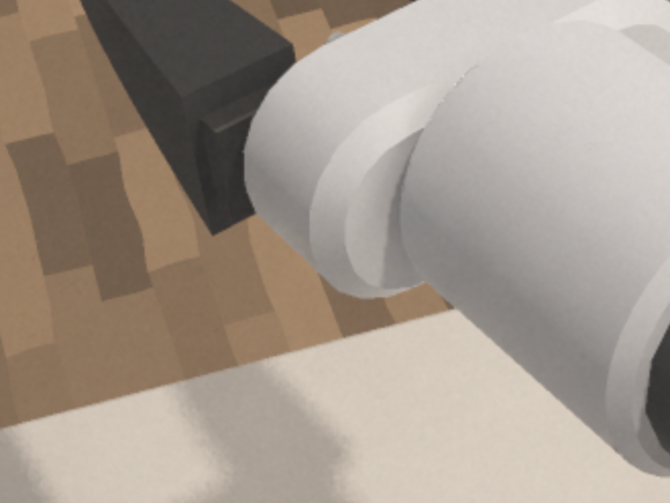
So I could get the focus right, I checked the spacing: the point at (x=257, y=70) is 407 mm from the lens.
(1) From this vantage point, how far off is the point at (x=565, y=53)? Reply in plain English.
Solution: Depth: 375 mm.
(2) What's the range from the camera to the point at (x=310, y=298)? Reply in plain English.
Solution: Depth: 1448 mm.
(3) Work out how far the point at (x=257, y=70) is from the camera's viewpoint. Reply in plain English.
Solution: Based on your figure, 407 mm.
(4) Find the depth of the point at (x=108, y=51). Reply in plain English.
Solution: That's 458 mm.
